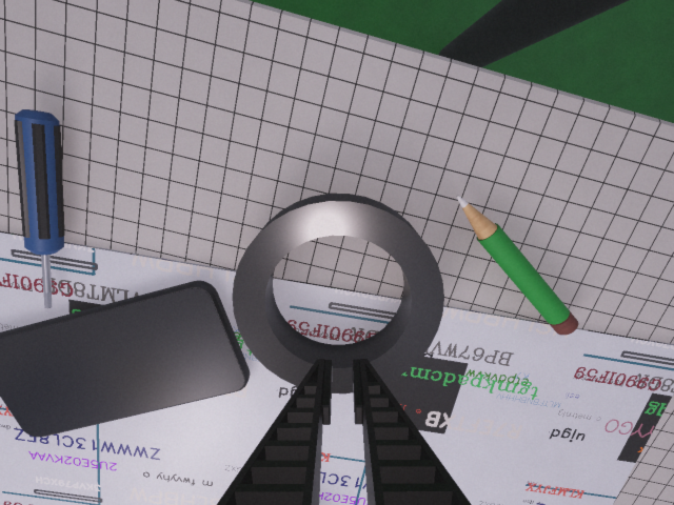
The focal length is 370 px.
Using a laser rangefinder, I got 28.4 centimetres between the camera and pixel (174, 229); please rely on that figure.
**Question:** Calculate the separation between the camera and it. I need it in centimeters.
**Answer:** 28.4cm

